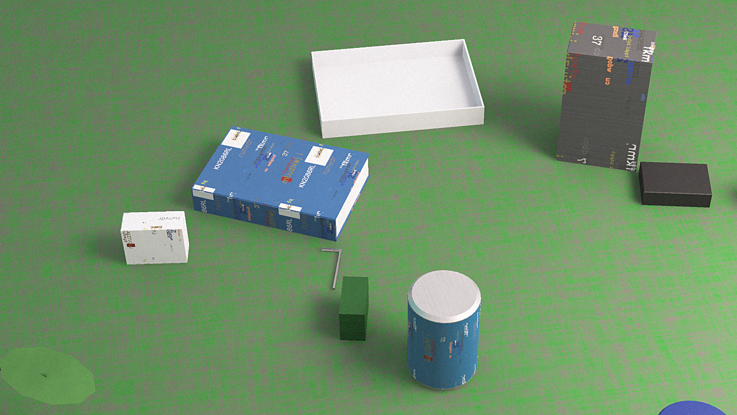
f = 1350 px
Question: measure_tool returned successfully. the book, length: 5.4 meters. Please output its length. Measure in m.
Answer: About 0.19 meters, going by the photo. Is 5.4 meters a typo?

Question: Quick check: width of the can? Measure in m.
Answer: 0.07 meters

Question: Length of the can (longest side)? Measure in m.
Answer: 0.13 meters

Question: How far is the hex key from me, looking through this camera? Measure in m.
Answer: 1.55 meters

